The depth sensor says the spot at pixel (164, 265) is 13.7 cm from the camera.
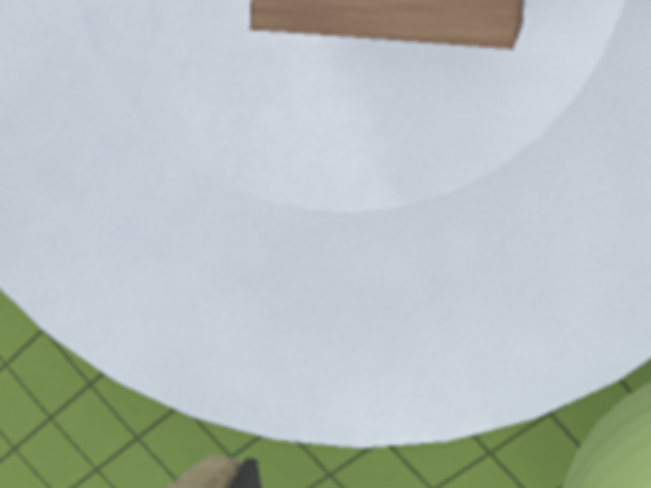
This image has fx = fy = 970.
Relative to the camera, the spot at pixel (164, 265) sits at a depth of 13.7 cm.
